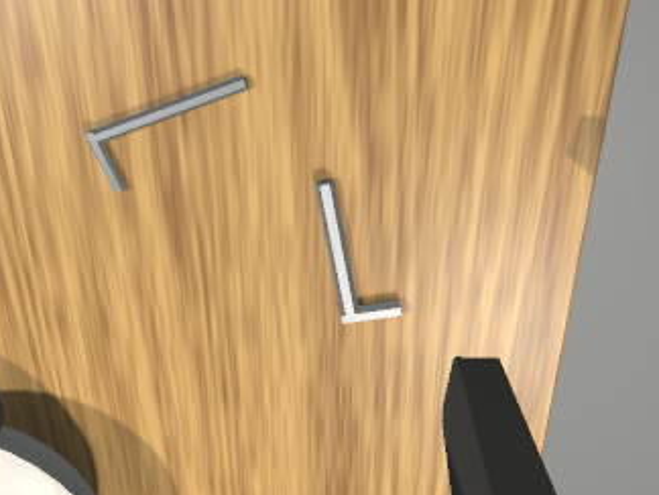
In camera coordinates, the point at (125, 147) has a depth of 303 mm.
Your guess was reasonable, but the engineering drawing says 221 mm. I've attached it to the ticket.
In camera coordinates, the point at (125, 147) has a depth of 221 mm.
